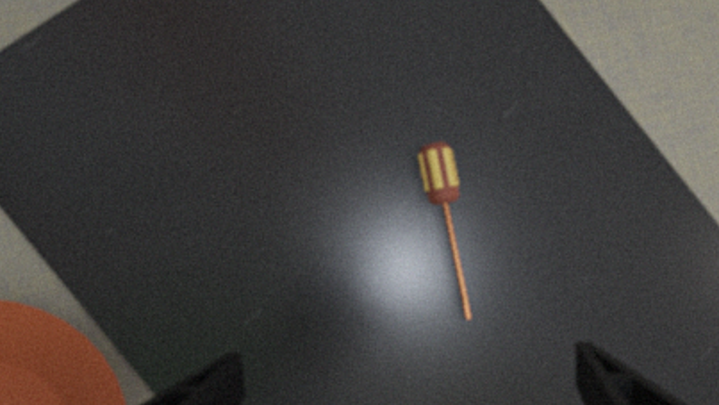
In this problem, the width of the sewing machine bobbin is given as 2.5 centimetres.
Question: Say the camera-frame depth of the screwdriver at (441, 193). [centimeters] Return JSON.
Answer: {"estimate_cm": 36.9}

